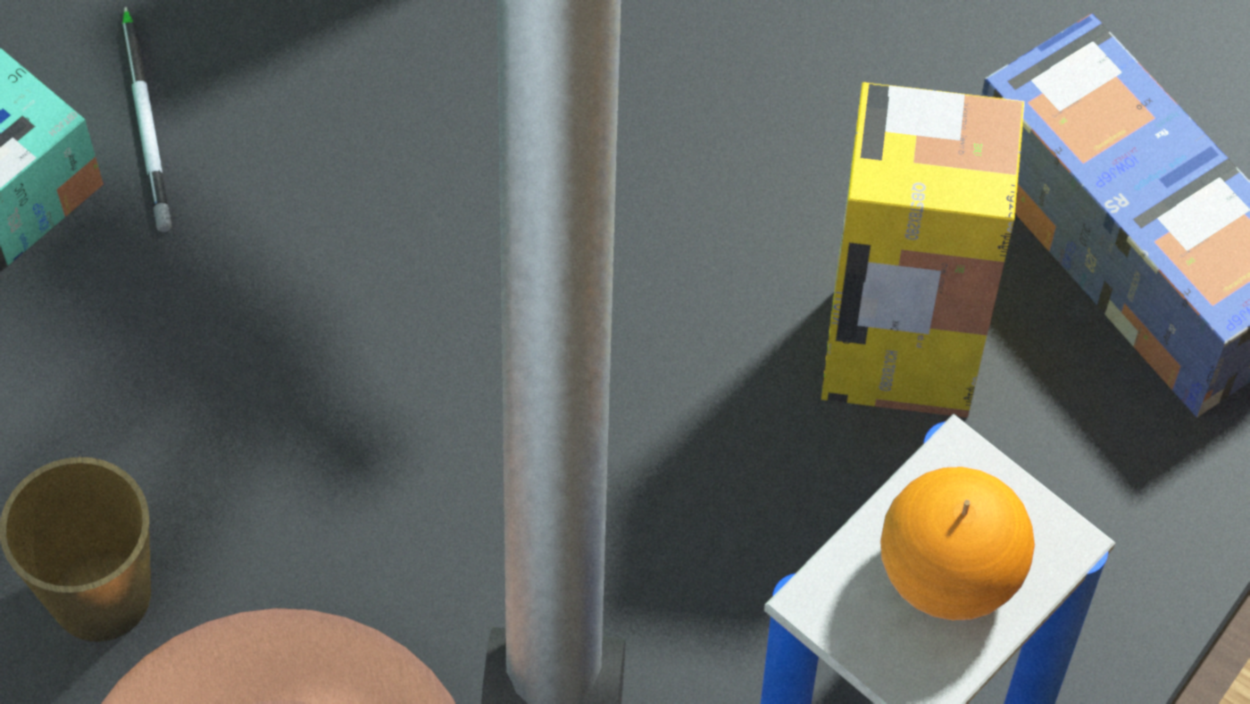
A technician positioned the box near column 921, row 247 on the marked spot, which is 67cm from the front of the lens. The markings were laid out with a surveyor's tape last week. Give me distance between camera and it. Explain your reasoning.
Depth = 67.0 cm (from the question)
Answer: 67.0 cm
